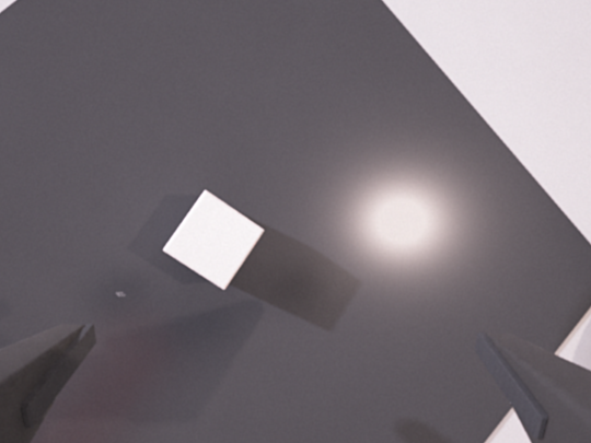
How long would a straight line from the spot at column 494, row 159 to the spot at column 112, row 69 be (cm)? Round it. 19 cm
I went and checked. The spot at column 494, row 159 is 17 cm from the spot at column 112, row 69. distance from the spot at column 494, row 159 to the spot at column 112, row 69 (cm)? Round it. 17 cm
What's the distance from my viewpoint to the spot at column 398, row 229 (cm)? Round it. 19 cm
